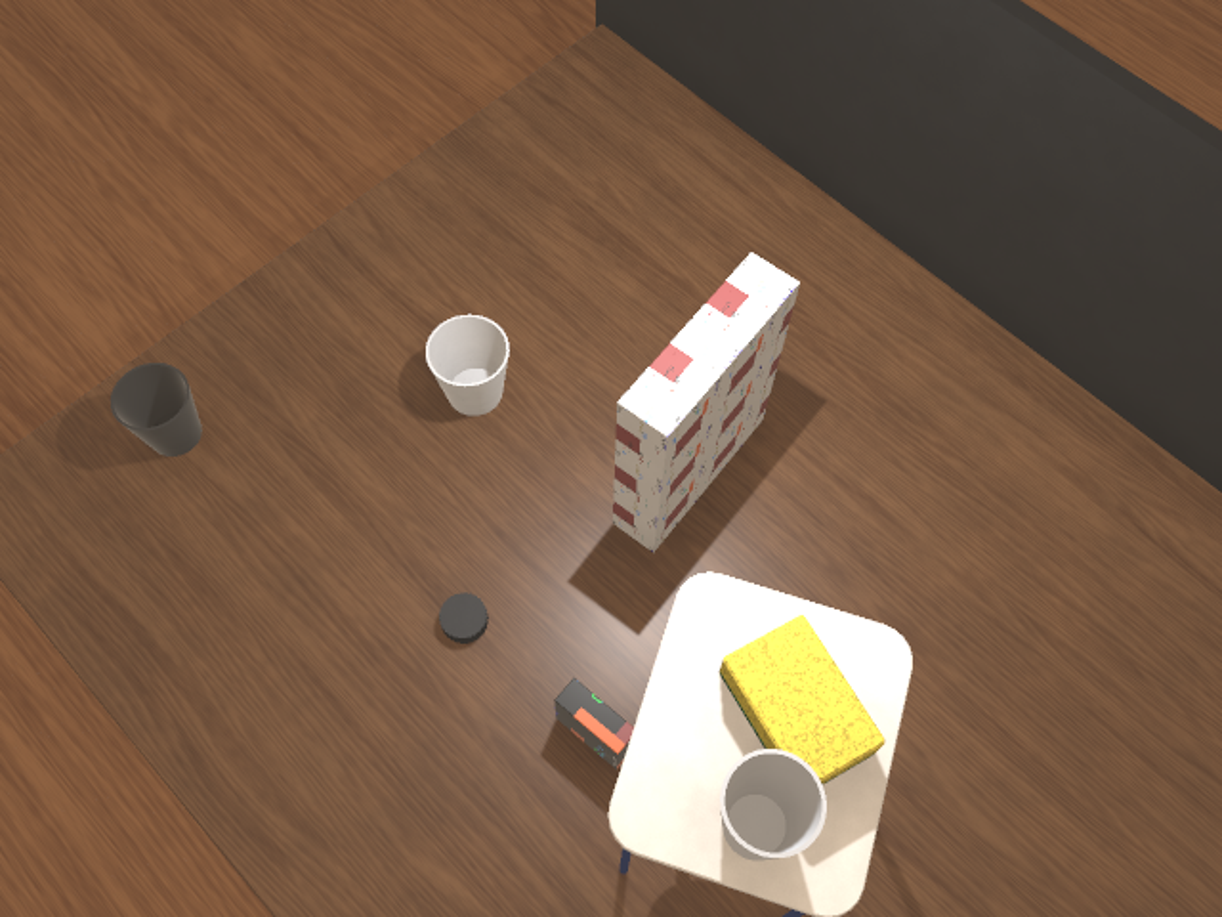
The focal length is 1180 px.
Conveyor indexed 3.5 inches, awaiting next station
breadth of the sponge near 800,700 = 2.9 inches
